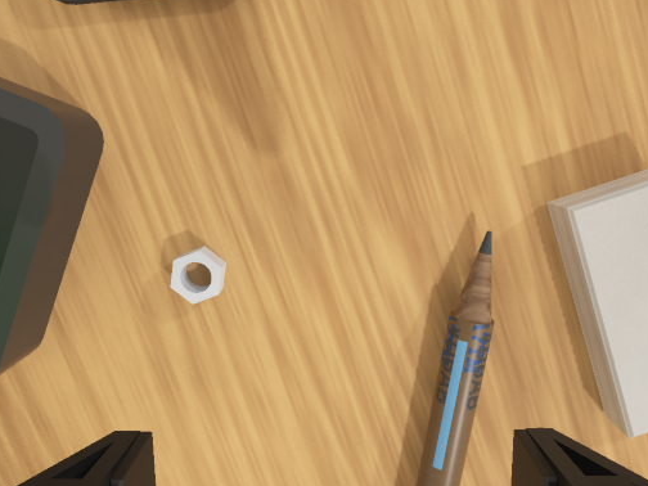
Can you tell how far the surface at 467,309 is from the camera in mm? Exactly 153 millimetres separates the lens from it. 153
